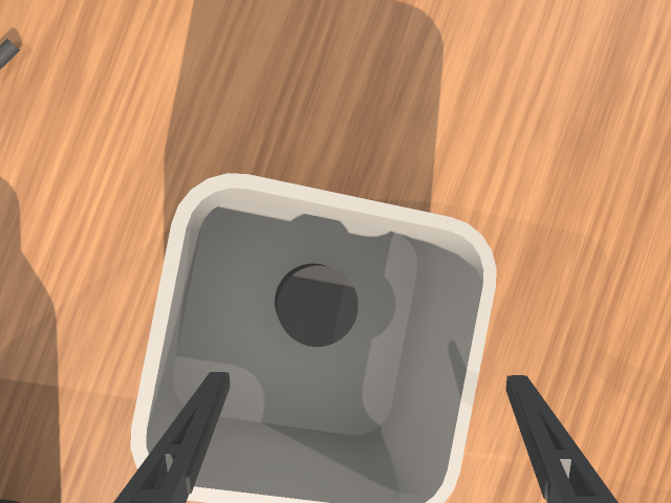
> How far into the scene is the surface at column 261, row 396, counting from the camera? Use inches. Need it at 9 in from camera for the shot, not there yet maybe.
~11 in
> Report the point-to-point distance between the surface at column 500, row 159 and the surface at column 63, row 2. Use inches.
~8 in
